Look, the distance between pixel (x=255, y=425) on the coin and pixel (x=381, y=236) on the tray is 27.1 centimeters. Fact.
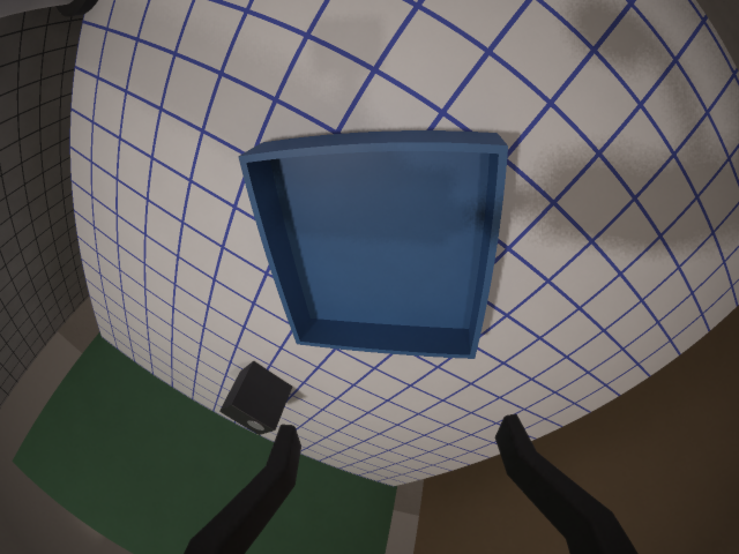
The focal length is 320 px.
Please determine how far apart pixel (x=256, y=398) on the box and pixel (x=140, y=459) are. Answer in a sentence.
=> I get 32.2 centimeters.
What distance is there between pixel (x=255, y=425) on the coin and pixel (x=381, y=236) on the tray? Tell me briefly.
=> 27.1 centimeters
